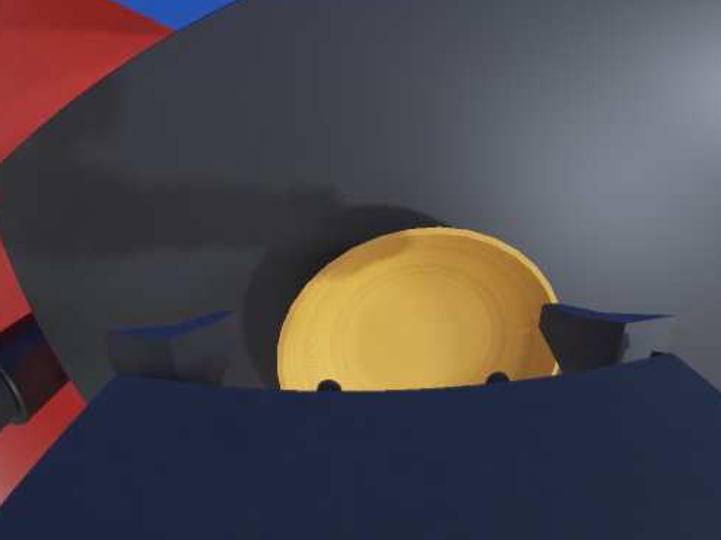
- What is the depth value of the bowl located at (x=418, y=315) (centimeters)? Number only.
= 21.1
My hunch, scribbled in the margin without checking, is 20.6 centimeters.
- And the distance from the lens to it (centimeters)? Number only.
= 21.1
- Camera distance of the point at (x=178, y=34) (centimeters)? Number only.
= 16.2
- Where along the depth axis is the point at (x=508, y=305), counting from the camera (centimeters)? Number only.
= 19.9
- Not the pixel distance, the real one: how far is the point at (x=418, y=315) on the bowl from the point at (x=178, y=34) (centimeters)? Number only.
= 20.7
